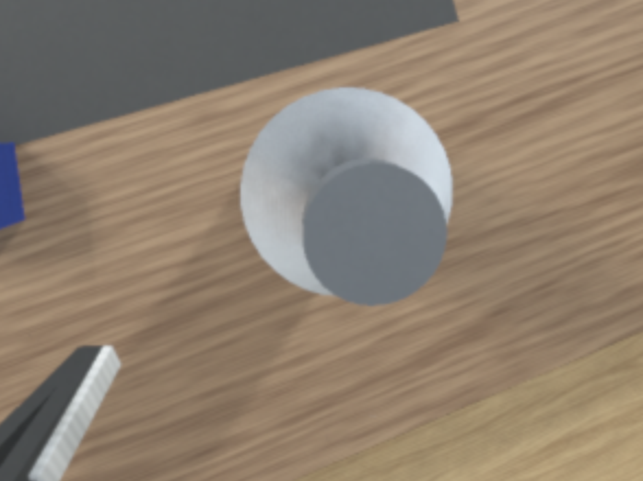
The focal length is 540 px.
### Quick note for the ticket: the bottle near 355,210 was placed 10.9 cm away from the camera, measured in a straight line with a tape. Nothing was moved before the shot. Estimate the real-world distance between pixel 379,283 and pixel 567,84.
I get 24.7 cm.

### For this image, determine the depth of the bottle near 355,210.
That's 10.9 cm.

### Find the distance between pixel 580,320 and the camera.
The camera is 32.8 cm from pixel 580,320.

